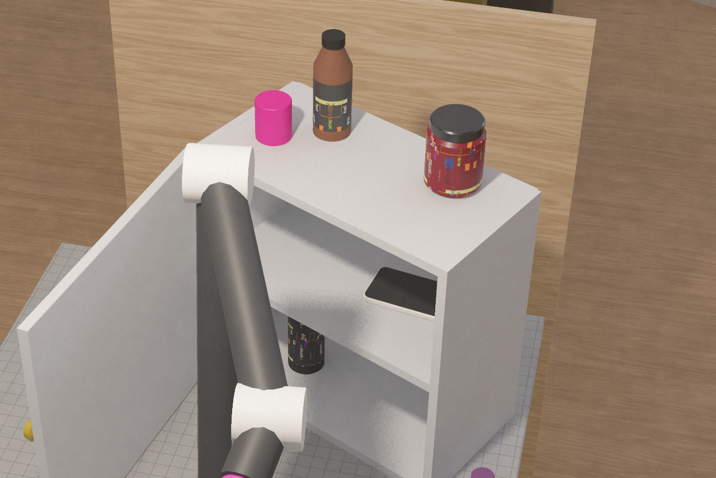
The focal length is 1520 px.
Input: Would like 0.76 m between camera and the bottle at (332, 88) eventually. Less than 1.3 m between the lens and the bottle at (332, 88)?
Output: Nope.
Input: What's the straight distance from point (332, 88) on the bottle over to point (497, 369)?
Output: 0.44 m.
